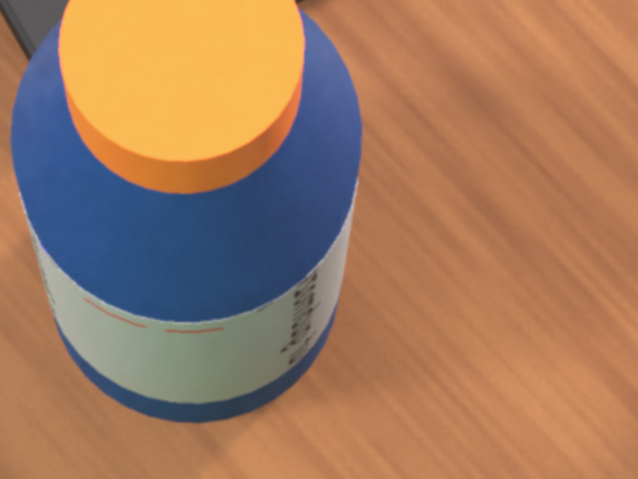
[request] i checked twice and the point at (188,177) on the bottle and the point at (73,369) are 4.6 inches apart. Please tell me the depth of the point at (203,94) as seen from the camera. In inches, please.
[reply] 13.5
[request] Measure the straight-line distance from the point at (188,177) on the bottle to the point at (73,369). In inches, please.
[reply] 4.6
